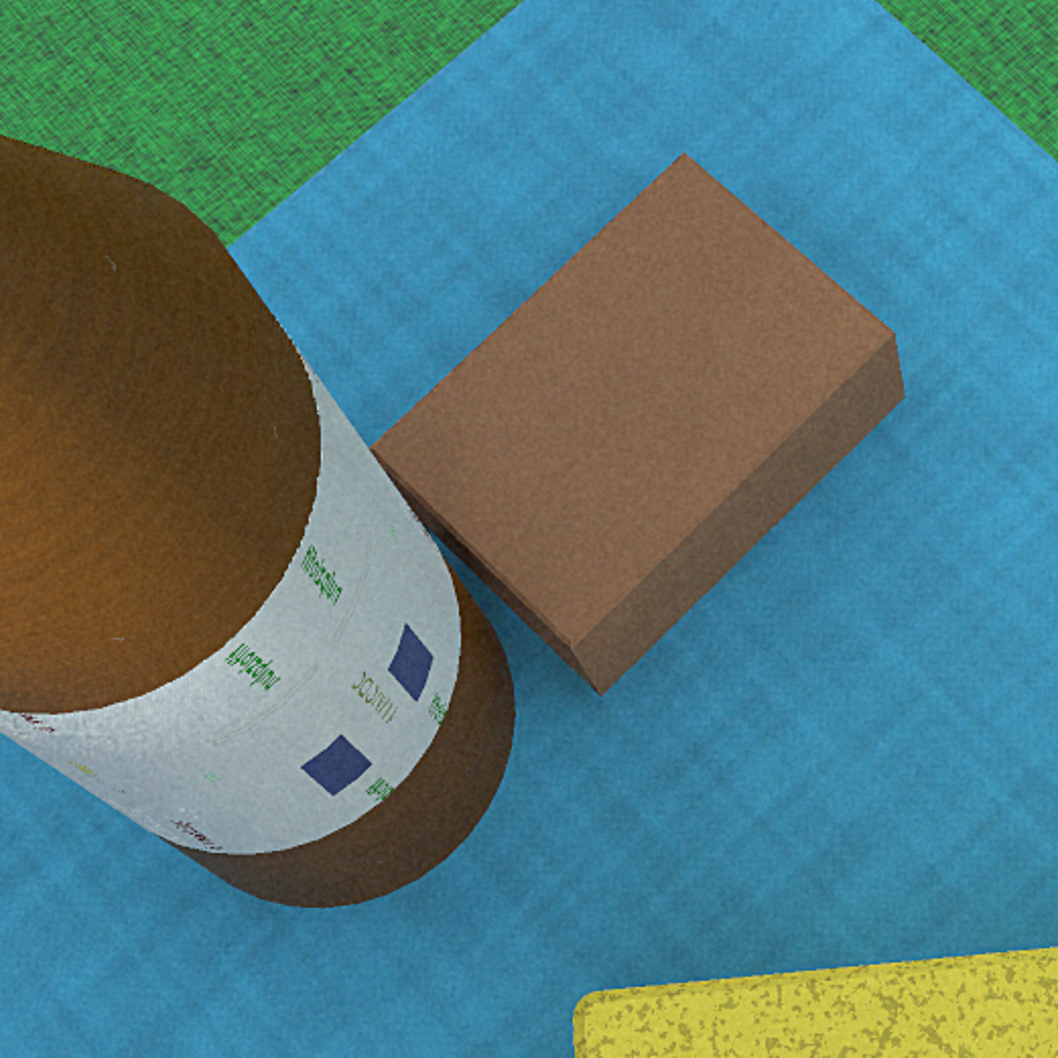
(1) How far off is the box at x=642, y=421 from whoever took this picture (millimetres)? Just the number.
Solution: 398
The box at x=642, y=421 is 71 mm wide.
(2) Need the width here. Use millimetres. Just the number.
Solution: 71
